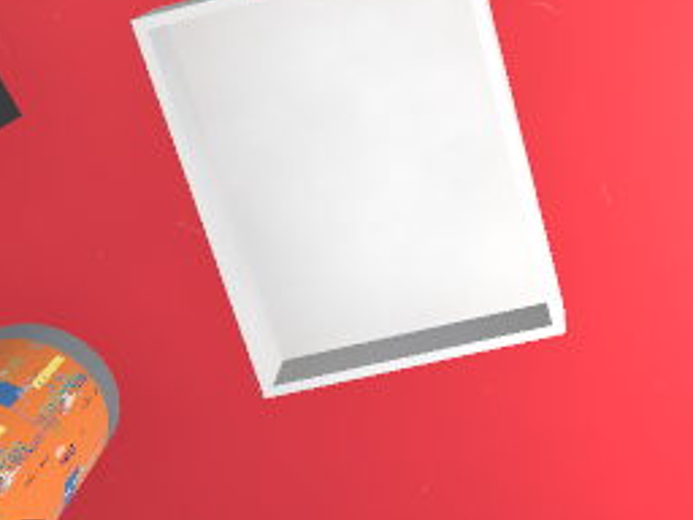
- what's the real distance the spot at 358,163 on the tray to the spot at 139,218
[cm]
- The straight-line distance between the spot at 358,163 on the tray and the spot at 139,218 is 9.2 cm.
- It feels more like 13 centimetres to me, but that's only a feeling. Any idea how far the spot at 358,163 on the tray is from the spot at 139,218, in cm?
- The segment joining the spot at 358,163 on the tray and the spot at 139,218 has a length of 9.2 cm.
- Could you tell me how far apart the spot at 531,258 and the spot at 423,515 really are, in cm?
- The distance from the spot at 531,258 to the spot at 423,515 is 12.9 cm.
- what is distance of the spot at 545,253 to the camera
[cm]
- Seen from the camera, the spot at 545,253 lies at a depth of 42.1 cm.
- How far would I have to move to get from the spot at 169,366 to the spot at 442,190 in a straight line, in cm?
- Taking depth into account, the spot at 169,366 and the spot at 442,190 are 13.9 cm apart.
